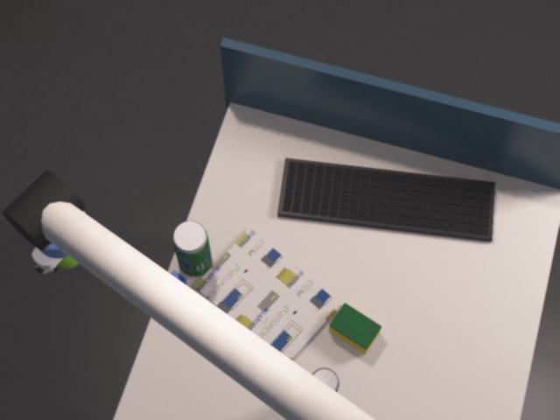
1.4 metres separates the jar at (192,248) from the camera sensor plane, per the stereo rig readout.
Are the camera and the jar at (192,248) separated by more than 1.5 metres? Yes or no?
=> no
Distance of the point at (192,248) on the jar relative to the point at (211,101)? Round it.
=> 1.1 metres
